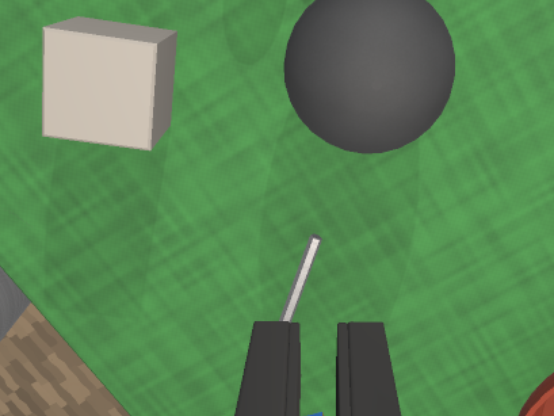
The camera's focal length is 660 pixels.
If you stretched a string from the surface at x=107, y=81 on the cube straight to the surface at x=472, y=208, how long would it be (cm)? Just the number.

17.4

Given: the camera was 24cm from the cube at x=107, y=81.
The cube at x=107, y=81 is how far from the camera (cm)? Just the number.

24

